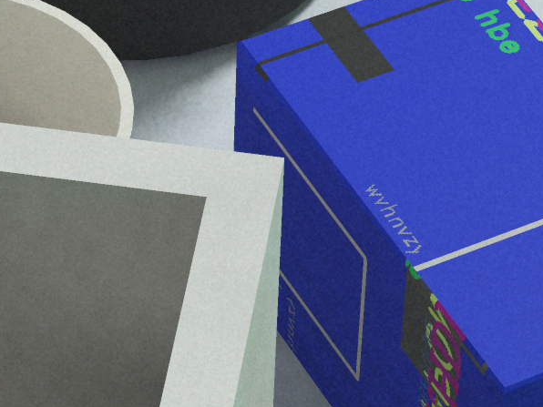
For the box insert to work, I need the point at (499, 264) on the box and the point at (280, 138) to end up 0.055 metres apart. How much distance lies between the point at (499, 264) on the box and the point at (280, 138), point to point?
about 0.074 metres
